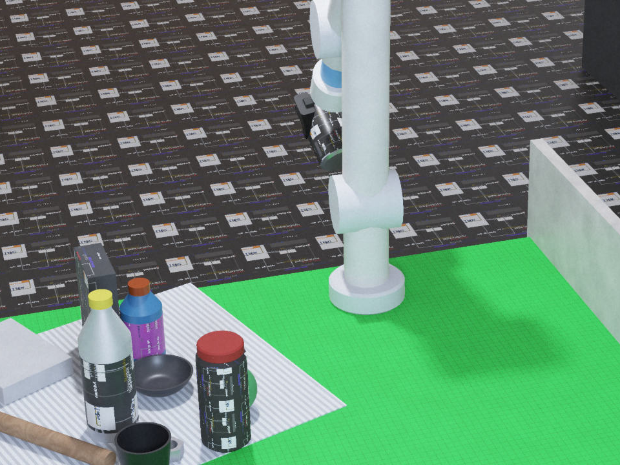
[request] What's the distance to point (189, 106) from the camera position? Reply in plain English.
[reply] The camera is 16.1 feet from point (189, 106).
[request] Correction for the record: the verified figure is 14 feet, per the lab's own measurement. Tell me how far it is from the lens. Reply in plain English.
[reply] 14 feet, going by the figure you gave.
